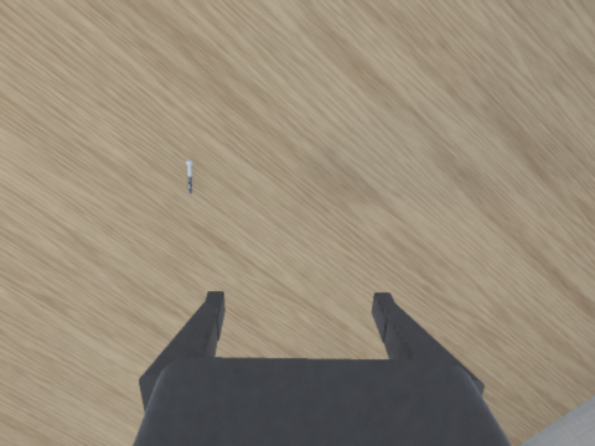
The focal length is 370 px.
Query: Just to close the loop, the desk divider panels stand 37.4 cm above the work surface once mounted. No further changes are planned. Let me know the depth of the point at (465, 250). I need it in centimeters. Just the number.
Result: 37.8
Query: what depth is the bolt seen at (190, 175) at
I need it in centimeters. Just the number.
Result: 32.6
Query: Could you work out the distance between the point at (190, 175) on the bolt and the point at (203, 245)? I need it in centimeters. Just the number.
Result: 7.2
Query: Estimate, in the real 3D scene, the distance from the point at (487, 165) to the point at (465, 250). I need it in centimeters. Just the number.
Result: 8.4
